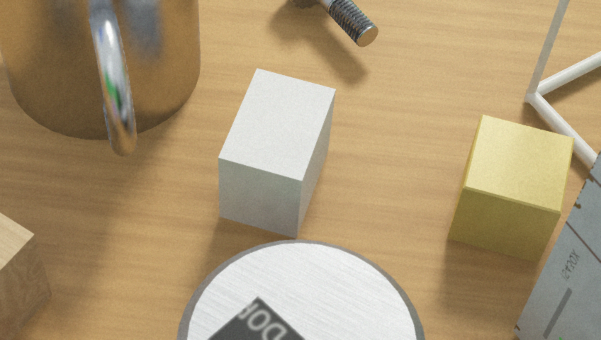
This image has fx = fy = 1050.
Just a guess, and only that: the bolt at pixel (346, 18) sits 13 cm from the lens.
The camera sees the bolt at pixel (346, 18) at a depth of 46.2 cm.
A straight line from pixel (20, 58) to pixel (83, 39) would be 3.6 cm long.
